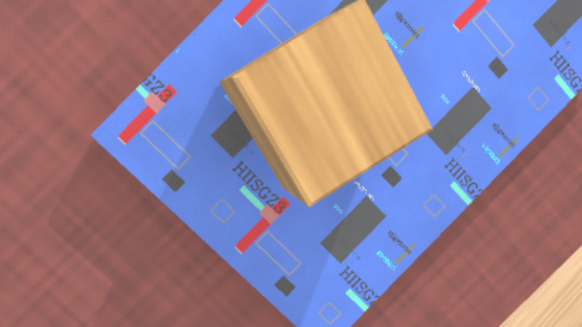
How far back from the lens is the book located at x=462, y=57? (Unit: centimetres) 27.3 cm
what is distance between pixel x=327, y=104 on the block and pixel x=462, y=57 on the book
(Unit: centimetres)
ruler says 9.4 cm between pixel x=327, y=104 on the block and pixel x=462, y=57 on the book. 9.4 cm
